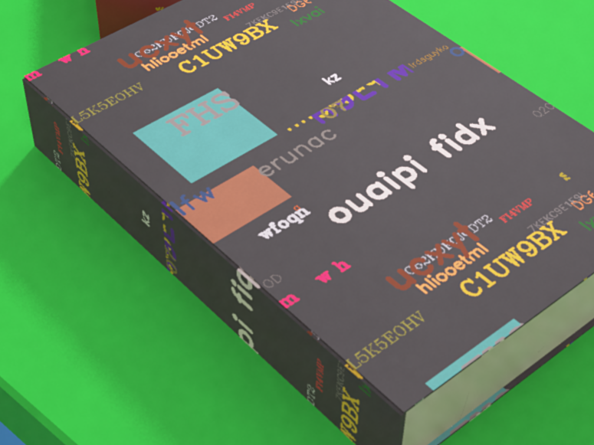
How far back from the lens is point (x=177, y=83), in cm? 46.9cm.
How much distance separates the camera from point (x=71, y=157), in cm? 47cm.
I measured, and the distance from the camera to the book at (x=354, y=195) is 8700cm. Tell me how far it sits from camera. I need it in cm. About 42.8cm, going by the photo. Is 8700cm a typo?
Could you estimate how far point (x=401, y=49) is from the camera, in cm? 48.5cm.
